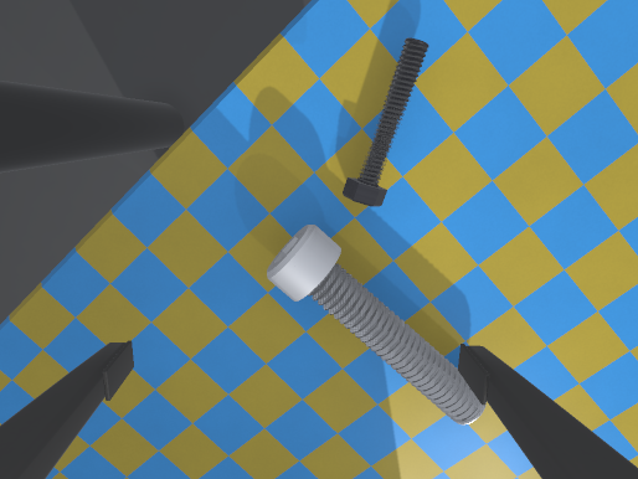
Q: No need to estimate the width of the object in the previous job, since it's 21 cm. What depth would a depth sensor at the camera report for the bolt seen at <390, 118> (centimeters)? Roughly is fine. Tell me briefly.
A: Somewhere near 15 cm.
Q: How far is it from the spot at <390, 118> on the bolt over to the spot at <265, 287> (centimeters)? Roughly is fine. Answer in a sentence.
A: That's roughly 8 cm.
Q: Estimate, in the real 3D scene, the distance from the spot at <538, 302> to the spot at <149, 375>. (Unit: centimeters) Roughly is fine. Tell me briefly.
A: About 16 cm apart.
